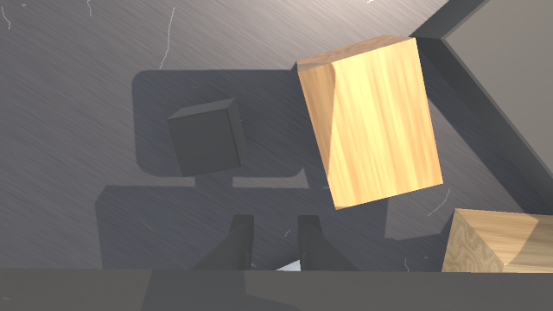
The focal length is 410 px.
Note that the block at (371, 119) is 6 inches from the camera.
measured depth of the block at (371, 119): 6 inches
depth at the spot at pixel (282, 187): 9 inches
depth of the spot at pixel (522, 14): 6 inches
